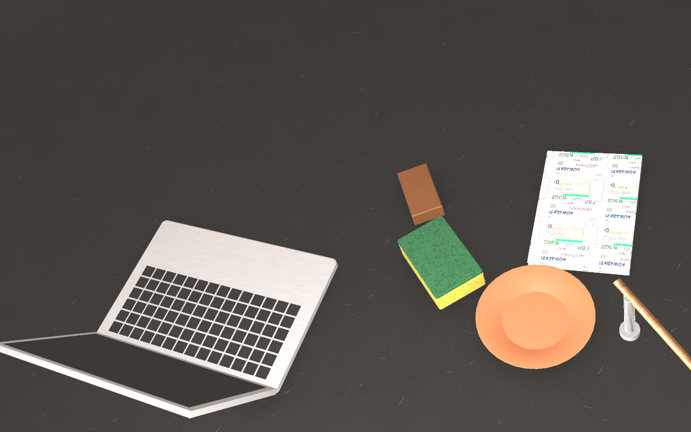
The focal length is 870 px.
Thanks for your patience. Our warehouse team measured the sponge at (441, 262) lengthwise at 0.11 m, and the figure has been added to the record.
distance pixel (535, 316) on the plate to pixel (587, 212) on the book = 0.16 m
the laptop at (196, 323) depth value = 1.175 m
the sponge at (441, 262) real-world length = 0.11 m
